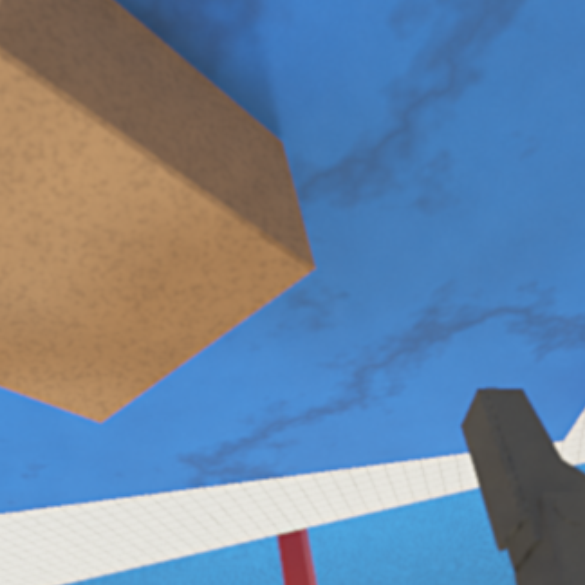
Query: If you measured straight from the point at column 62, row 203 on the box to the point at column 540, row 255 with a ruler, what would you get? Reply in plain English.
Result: roughly 15.5 centimeters
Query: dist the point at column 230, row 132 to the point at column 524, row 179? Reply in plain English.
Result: They're about 9.1 centimeters apart.
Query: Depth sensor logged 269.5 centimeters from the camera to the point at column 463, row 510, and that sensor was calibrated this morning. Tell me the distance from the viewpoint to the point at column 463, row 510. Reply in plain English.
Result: 269.5 centimeters.
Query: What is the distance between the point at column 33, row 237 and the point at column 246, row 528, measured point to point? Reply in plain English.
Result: I get 27 centimeters.
